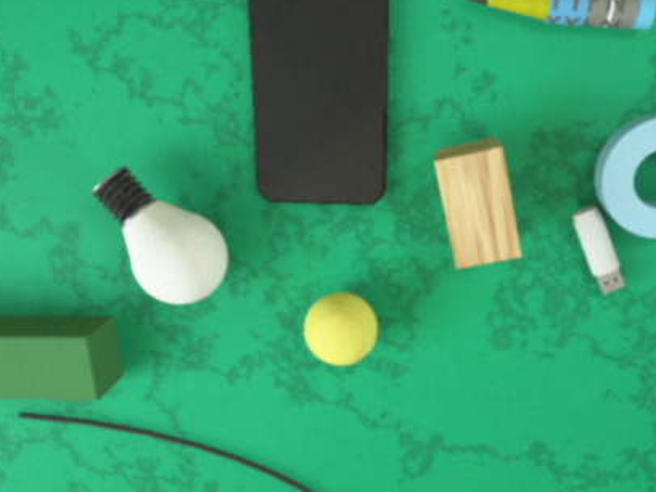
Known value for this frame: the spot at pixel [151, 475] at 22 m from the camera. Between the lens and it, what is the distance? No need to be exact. I think there's been a mix-up: it looks like 0.48 m, not 22 m.
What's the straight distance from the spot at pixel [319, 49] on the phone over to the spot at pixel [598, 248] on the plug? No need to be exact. 0.19 m
